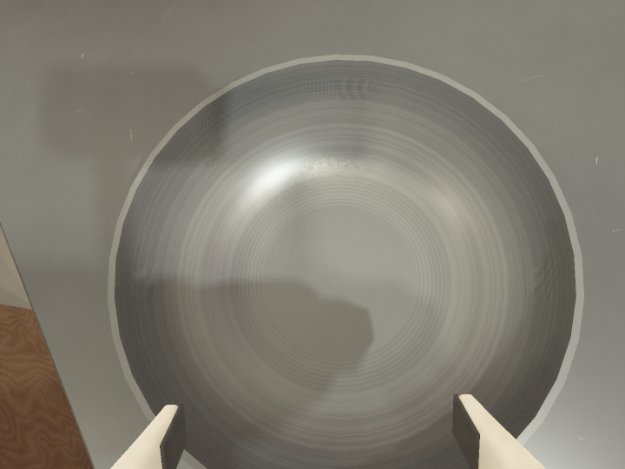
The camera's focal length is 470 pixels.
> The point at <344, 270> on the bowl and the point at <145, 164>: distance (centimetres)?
About 10.8 centimeters.
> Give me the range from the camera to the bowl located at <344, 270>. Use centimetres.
About 23.9 centimeters.
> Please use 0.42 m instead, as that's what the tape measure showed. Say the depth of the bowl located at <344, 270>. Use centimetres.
42 centimeters.
